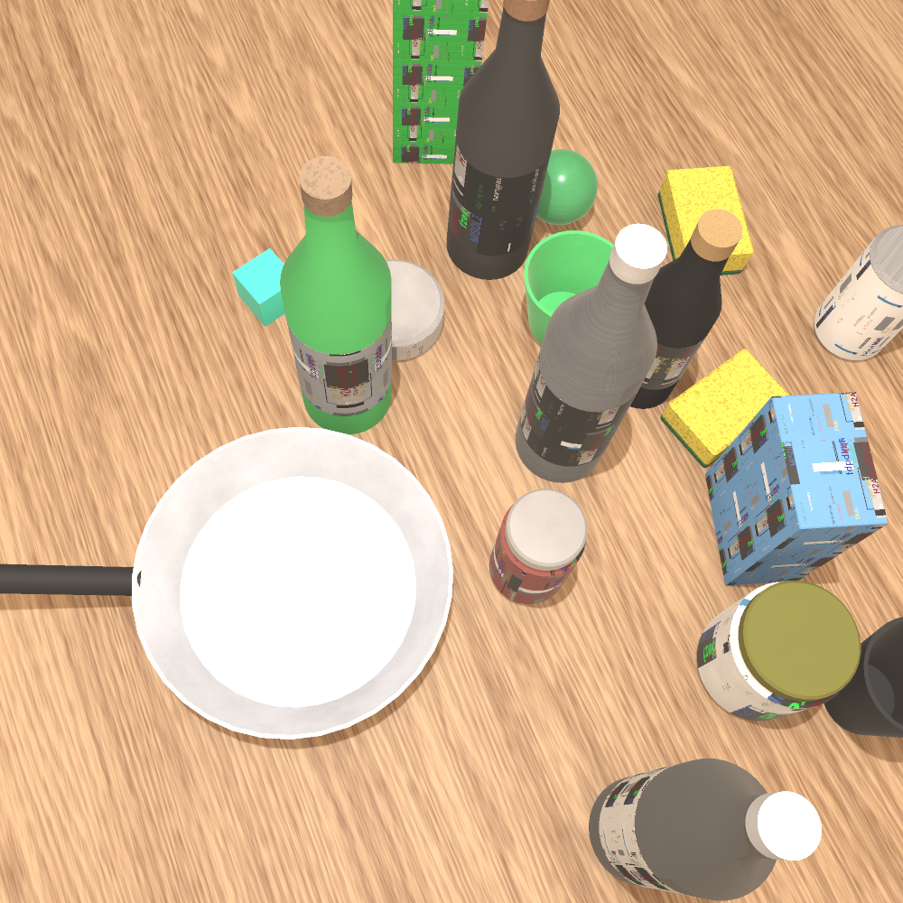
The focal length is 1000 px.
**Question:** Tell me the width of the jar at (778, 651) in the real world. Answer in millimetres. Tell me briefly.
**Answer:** The width of the jar at (778, 651) is 87 mm.

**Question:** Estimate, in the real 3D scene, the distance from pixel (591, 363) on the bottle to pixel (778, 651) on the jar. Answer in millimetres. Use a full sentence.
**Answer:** As the crow flies, pixel (591, 363) on the bottle to pixel (778, 651) on the jar is 239 mm.

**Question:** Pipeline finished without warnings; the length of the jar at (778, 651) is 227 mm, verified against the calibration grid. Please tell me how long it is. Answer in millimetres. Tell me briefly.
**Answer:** Along its longest axis, the jar at (778, 651) measures 227 mm.

